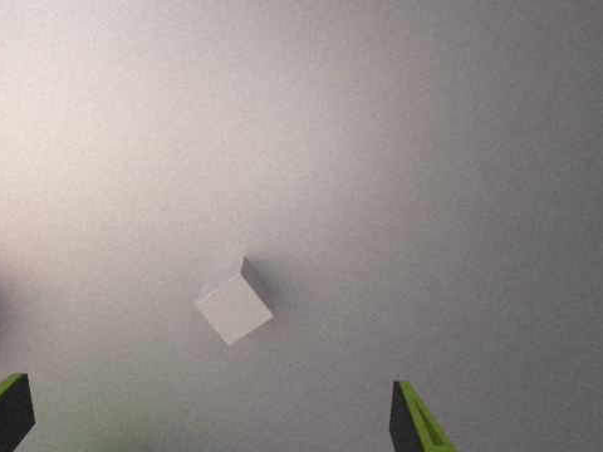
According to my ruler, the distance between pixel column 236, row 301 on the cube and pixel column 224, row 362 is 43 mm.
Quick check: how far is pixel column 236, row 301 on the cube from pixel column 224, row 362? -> 43 mm.
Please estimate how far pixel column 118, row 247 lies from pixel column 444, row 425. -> 160 mm.
